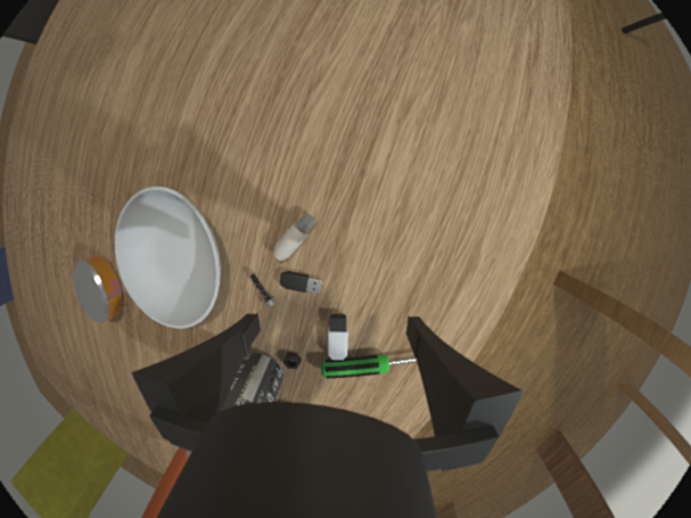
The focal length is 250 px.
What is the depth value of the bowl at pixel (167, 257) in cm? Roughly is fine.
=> 21 centimetres
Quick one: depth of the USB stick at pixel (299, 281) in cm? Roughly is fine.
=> 21 centimetres
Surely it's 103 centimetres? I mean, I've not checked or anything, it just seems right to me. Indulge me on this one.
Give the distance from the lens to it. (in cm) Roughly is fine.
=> 21 centimetres
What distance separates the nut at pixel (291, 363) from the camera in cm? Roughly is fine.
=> 24 centimetres
